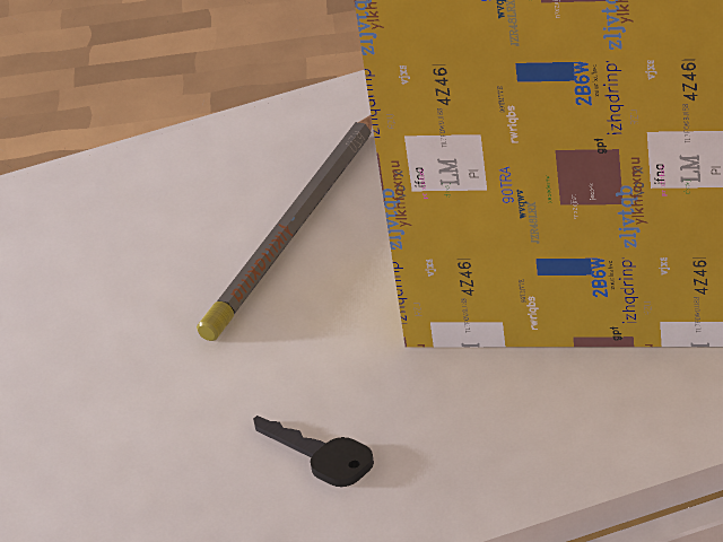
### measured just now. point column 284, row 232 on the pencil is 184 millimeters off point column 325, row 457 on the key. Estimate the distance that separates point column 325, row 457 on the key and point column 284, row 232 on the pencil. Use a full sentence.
Between point column 325, row 457 on the key and point column 284, row 232 on the pencil, the distance is 184 millimeters.

